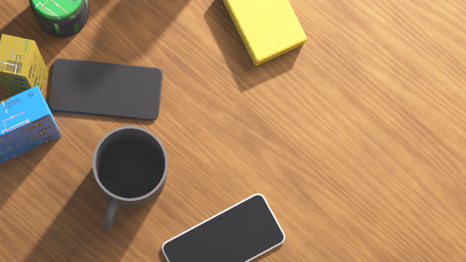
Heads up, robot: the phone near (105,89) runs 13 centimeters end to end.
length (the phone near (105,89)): 13 centimeters
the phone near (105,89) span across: 6 centimeters
